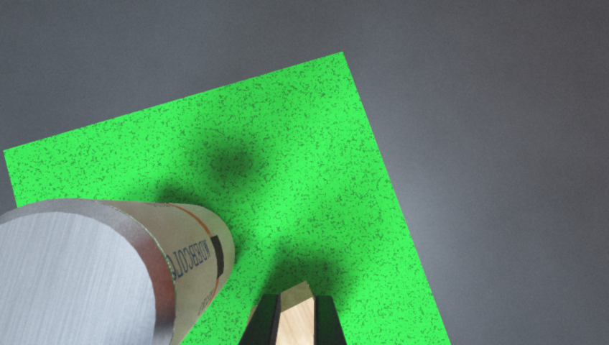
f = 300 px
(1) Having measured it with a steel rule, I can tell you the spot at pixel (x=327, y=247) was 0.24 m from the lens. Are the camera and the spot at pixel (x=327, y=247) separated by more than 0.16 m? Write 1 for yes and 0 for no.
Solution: 1
